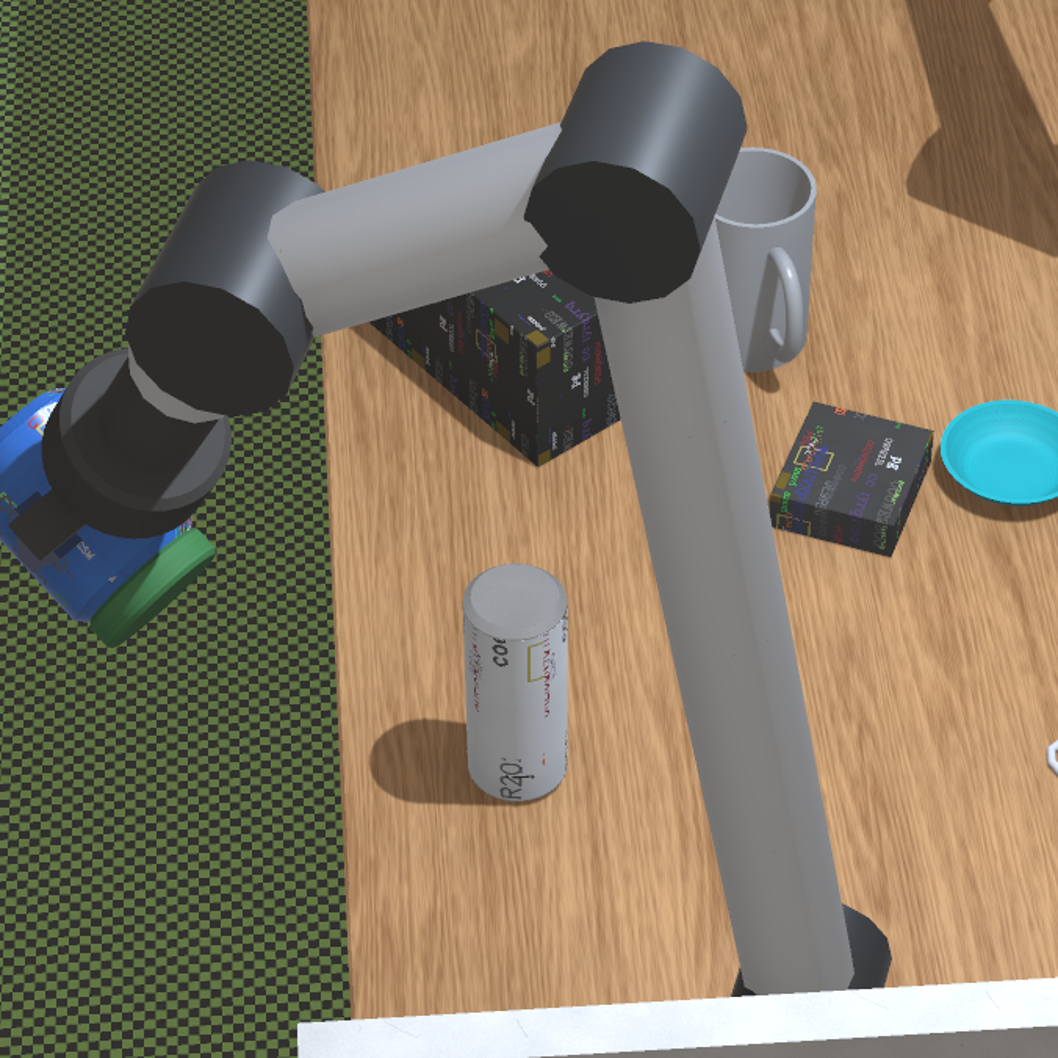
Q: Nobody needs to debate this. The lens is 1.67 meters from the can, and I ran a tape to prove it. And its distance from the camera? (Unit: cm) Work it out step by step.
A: Depth = 167.0 cm (given)
No estimate is needed, so the answer is 167.0 cm.
